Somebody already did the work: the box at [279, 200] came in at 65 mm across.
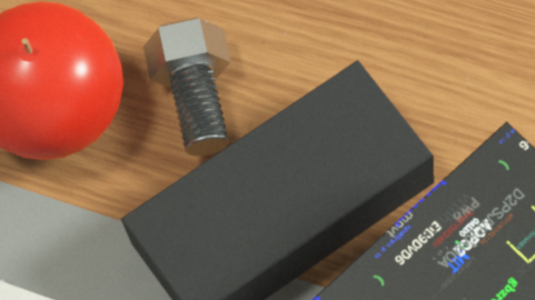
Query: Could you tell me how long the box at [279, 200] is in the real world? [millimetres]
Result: 128 mm
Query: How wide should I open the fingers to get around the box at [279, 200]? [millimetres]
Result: 65 mm
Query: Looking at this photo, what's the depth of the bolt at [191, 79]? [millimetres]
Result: 979 mm
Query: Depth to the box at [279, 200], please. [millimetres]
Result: 946 mm
